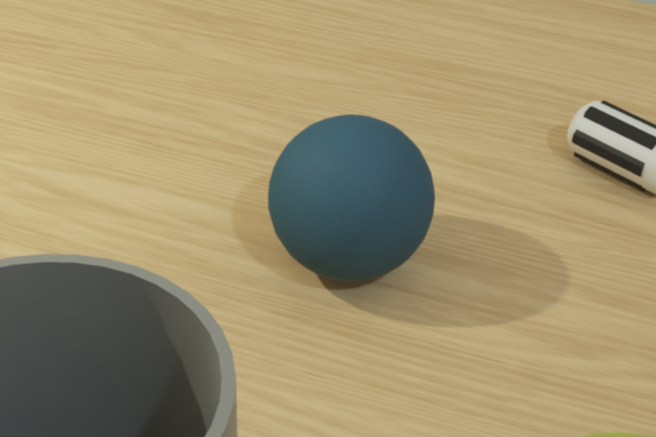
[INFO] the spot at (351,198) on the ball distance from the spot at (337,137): 0.9 inches
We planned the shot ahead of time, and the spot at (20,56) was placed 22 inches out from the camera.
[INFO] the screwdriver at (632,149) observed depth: 18.9 inches
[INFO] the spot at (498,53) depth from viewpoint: 22.6 inches
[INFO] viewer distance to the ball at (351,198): 16 inches
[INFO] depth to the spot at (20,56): 22 inches
